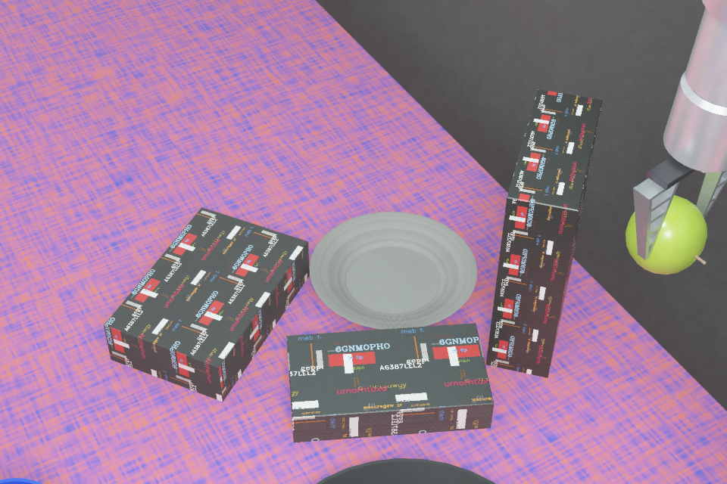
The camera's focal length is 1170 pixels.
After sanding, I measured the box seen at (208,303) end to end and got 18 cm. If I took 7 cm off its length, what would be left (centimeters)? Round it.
11 cm
